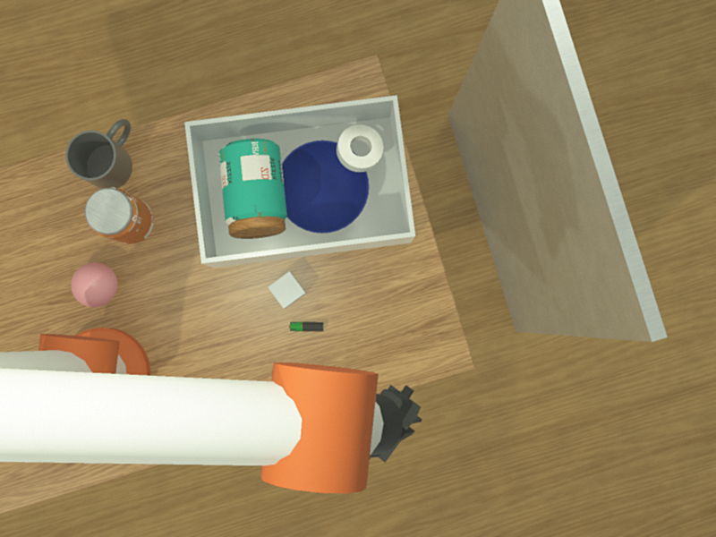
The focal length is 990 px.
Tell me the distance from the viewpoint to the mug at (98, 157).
Its depth is about 4.9 ft.
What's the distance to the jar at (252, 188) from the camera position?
That's 4.5 ft.
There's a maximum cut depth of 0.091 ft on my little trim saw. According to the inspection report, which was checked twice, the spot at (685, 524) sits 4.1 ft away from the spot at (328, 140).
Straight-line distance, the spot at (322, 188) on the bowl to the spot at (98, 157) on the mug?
Straight line: 1 ft.
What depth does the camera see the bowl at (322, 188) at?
4.5 ft.
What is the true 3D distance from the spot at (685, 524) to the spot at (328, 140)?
From what you told me, 4.1 ft.
